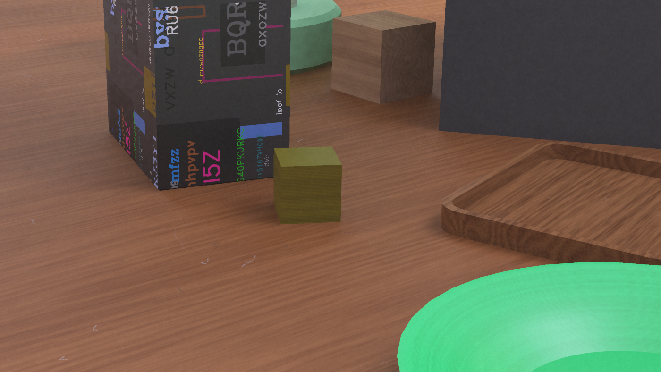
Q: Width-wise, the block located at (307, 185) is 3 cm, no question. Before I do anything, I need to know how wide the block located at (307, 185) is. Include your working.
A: Real size ≈ 3.0 cm (your figure)
Answer: 3.0 cm
